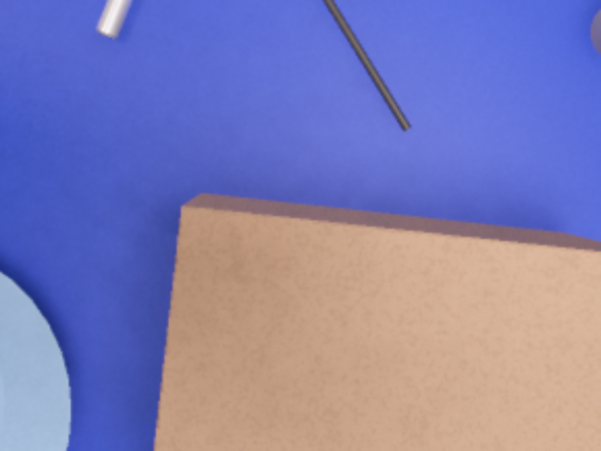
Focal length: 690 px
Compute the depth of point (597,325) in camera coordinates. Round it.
approx. 24 cm
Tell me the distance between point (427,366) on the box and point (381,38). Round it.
approx. 15 cm
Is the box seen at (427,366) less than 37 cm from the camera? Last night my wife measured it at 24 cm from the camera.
yes
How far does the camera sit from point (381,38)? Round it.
approx. 31 cm
